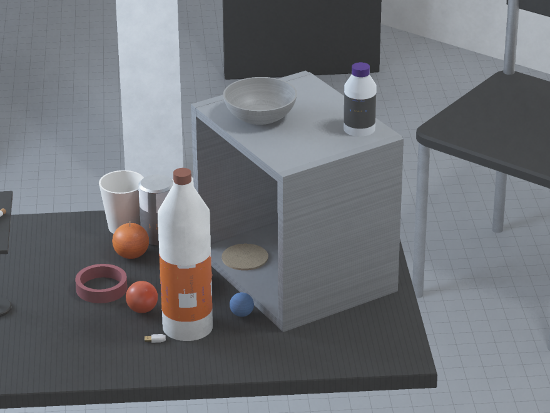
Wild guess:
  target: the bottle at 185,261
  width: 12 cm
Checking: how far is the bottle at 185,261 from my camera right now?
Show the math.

Physical span ≈ 8.6 cm
Endpoints: (160, 255), (210, 253)
Apparent span = √((210 - 160)² + (255 - 253)²) = 50 px
Focal length ≈ 1770 px
Depth = focal length × physical span / apparent span = 1770 × 8.6 / 50 = 304.4 cm
